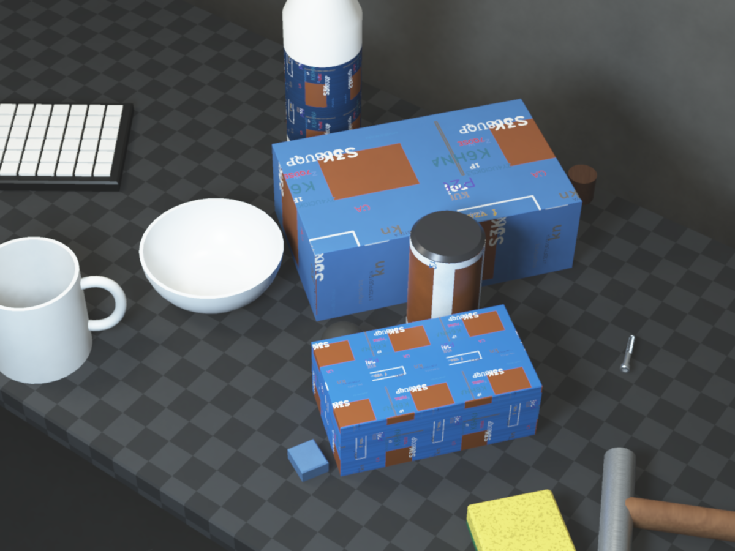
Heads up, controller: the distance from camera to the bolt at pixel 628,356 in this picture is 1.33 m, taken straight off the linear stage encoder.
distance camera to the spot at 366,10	1.87 m.
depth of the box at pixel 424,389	1.22 m.
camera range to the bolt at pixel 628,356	1.33 m.
